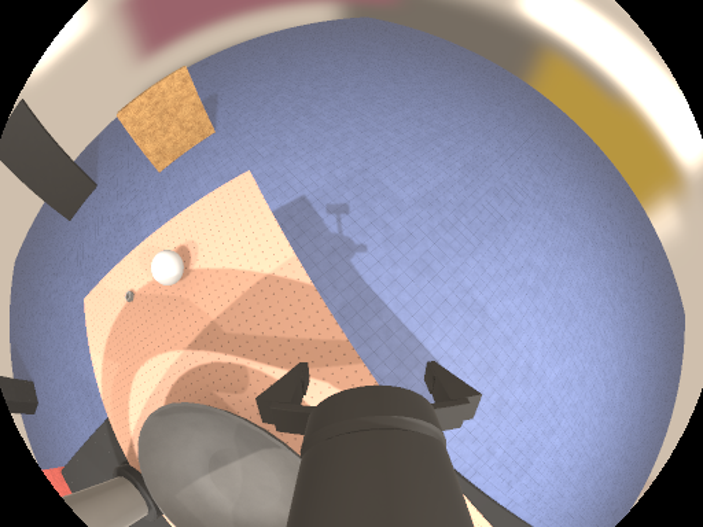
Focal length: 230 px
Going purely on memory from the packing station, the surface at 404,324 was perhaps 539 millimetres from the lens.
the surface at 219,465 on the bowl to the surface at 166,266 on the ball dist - 213 millimetres
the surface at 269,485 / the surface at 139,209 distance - 1680 millimetres
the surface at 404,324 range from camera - 852 millimetres
